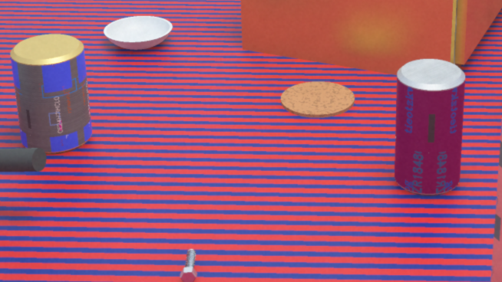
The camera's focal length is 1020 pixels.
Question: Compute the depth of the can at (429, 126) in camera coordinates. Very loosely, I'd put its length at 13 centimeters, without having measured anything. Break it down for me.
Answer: Physical span ≈ 13.4 cm
Endpoints: (426, 195), (431, 59)
Span in pixels = √((431 - 426)² + (195 - 59)²) = 136 px
Distance from the camera = focal length · physical span / span in pixels = 1020 · 13.4 / 136 = 100.5 cm
